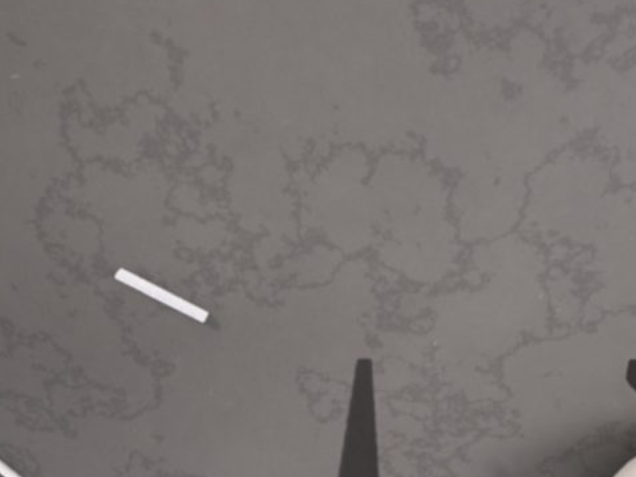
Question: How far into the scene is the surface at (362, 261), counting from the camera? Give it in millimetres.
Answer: 170 millimetres

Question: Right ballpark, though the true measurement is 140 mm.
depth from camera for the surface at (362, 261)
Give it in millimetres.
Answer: 140 millimetres

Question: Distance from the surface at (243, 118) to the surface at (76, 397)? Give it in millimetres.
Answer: 138 millimetres

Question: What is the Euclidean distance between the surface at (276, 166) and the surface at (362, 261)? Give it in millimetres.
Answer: 43 millimetres

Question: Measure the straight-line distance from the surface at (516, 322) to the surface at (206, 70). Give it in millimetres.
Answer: 133 millimetres

